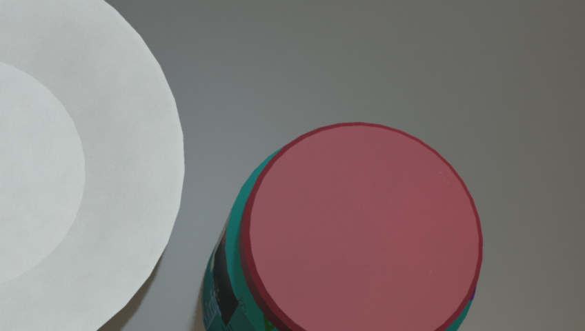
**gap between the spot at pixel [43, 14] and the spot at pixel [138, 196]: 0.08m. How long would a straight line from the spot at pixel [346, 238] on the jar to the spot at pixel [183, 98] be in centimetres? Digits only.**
13.3

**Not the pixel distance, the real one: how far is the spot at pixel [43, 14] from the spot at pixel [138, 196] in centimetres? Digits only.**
8

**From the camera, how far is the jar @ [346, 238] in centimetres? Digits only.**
56.4

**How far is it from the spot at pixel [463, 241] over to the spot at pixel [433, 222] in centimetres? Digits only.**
1.2

